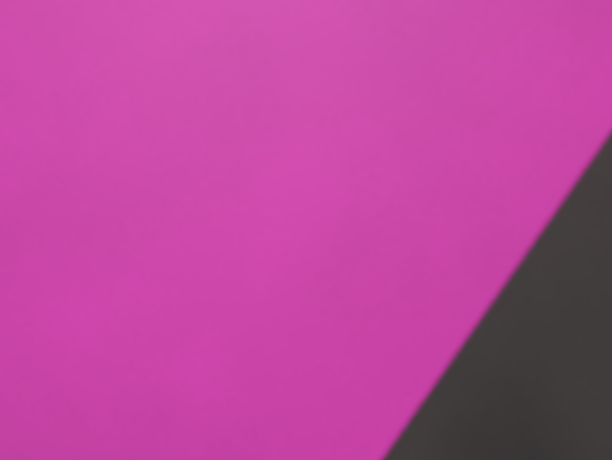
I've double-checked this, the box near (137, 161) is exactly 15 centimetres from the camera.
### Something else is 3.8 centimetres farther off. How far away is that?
That comes to 18.8 centimetres.

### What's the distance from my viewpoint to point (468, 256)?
That's 15.6 centimetres.

